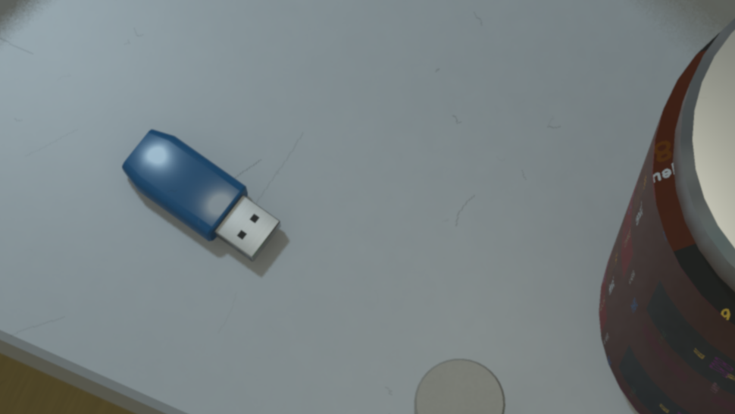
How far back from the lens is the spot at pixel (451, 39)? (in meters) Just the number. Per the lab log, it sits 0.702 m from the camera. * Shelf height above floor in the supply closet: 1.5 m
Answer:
0.702
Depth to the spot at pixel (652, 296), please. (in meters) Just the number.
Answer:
0.557
